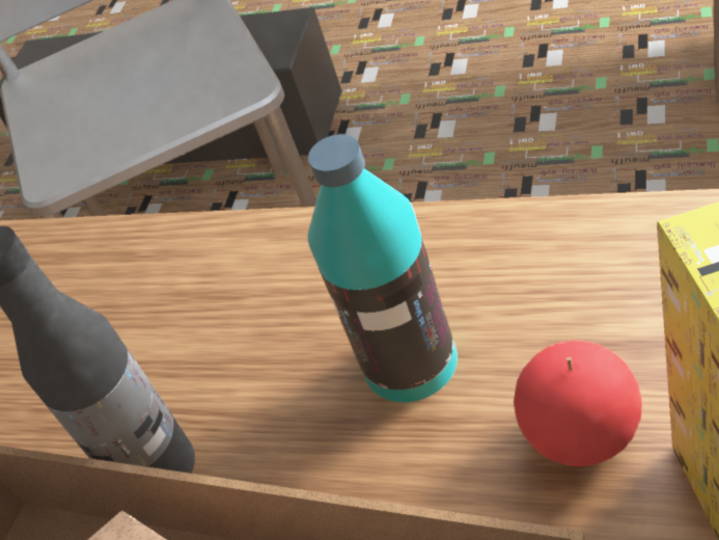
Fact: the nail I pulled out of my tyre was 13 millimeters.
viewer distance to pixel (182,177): 2217 millimeters
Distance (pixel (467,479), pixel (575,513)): 70 millimeters
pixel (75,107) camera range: 1661 millimeters
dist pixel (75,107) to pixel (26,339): 1167 millimeters
